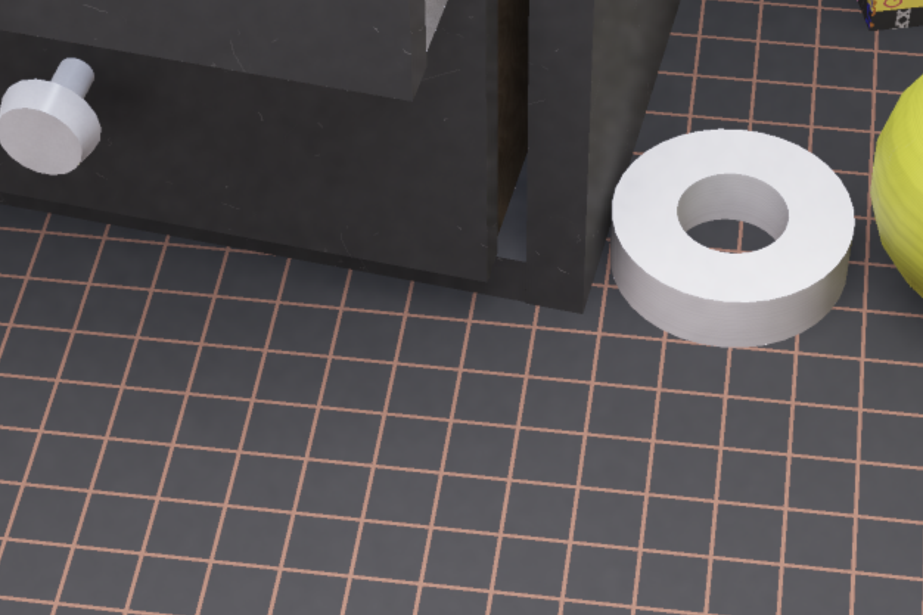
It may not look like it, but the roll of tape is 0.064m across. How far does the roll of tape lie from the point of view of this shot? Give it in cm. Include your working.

Physical size = 6.4 cm (given)
Edge pixels: (612, 221), (847, 255)
Size in the image = sqrt((847 - 612)^2 + (255 - 221)^2) = 237 px
Focal length: about 2520 px
Depth = focal length * physical size / size in the image = 2520 * 6.4 / 237 = 68.1 cm
